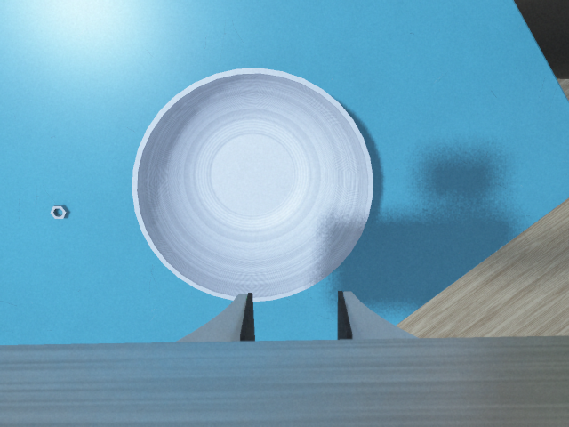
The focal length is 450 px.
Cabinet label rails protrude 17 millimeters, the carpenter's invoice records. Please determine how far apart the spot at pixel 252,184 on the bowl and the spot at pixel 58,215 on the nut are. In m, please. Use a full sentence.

Going straight from the spot at pixel 252,184 on the bowl to the spot at pixel 58,215 on the nut covers 0.145 m.

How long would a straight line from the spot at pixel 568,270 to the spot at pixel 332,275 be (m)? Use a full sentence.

The spot at pixel 568,270 and the spot at pixel 332,275 are 1.098 m apart.

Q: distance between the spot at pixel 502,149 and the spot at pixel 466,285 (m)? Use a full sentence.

Taking depth into account, the spot at pixel 502,149 and the spot at pixel 466,285 are 0.912 m apart.

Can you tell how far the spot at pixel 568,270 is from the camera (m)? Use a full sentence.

Relative to the camera, the spot at pixel 568,270 sits at a depth of 1.205 m.

